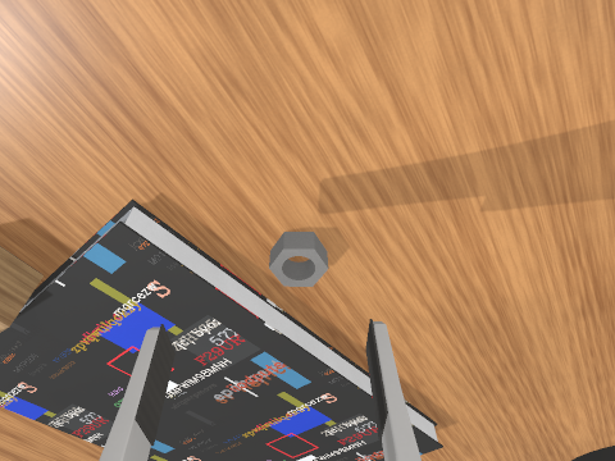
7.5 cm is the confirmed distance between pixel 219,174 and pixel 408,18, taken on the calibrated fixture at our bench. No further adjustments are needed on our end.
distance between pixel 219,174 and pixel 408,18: 7.5 cm
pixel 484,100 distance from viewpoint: 13 cm
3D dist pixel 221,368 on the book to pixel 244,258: 5.8 cm
